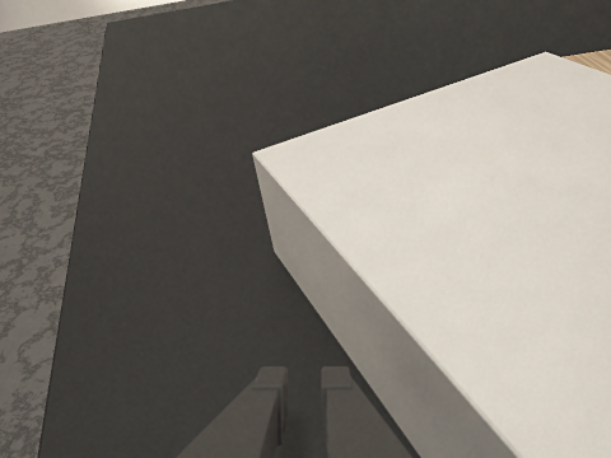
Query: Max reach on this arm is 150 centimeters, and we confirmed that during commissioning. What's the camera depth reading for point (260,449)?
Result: 10.4 centimeters
